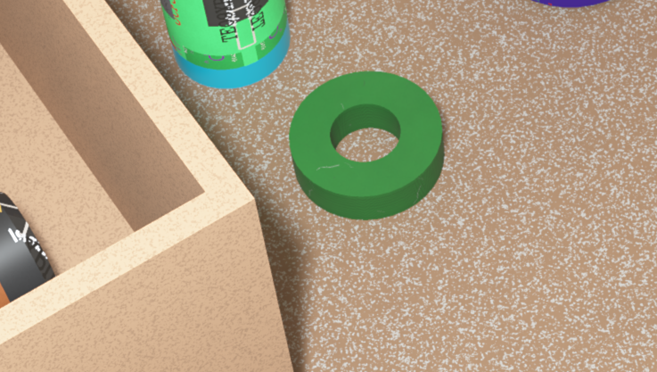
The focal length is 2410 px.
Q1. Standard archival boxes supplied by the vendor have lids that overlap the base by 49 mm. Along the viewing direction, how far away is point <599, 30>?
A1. 1127 mm.

